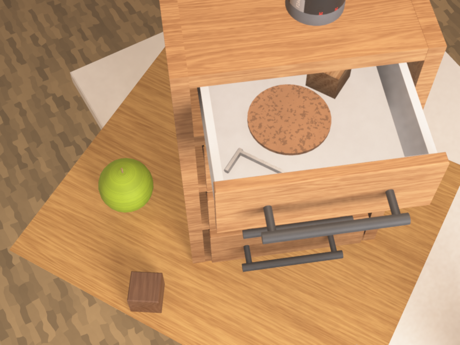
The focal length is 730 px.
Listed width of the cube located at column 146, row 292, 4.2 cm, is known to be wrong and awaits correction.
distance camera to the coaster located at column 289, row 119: 75.8 cm
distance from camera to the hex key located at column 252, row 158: 73.3 cm
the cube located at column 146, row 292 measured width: 4.7 cm
